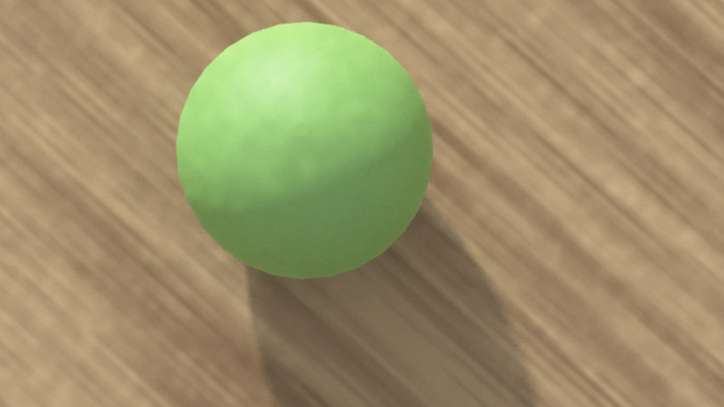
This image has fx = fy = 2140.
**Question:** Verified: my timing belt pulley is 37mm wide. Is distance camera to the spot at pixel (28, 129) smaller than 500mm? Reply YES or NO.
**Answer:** YES

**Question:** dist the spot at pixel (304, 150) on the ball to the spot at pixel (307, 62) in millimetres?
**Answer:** 14

